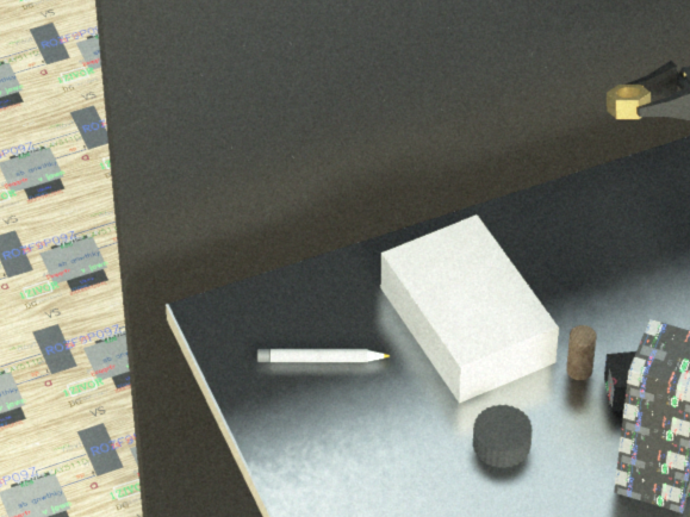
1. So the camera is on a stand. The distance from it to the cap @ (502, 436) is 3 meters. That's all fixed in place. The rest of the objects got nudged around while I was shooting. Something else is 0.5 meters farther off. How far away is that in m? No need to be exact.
3.5
